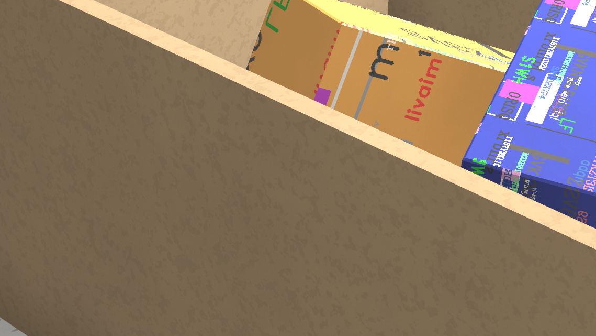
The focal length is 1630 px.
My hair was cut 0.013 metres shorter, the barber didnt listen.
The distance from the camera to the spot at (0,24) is 0.623 metres.
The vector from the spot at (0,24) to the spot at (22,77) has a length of 0.022 metres.
